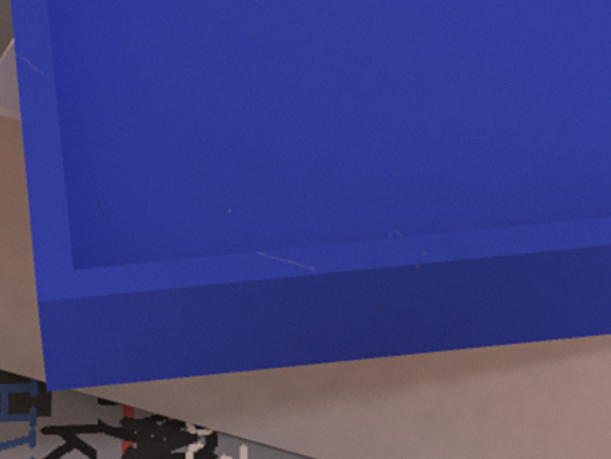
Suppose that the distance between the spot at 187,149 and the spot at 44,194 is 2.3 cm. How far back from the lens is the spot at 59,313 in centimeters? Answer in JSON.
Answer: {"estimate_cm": 33.1}
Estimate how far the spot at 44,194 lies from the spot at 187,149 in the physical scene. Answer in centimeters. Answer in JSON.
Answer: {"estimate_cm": 2.3}
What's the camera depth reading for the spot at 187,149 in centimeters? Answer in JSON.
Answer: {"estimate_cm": 35.8}
